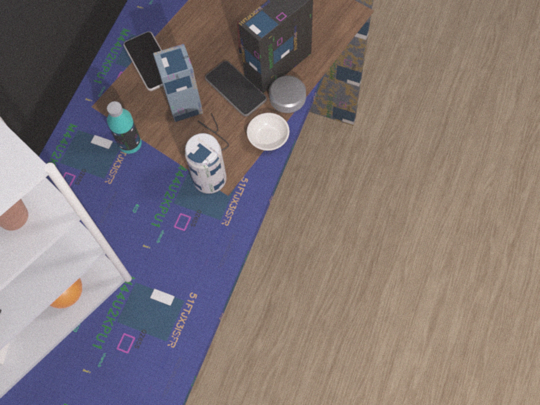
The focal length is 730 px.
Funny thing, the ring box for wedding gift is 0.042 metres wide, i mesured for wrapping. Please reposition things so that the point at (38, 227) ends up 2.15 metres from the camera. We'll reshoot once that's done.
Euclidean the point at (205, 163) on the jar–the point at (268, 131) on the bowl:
0.24 metres
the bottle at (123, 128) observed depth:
1.57 metres
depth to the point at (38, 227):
1.22 metres
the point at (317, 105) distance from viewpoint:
2.7 metres
